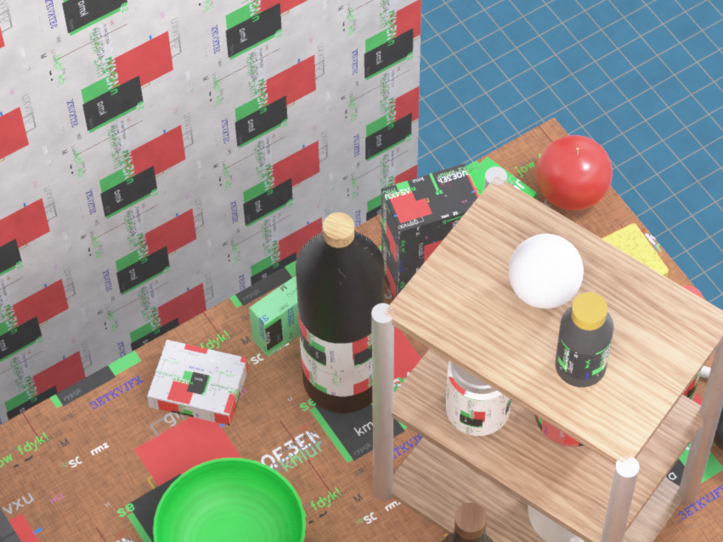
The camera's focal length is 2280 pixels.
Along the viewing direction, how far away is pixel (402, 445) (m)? About 2.41 metres.
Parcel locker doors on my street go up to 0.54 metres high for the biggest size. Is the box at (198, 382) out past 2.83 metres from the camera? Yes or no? No.
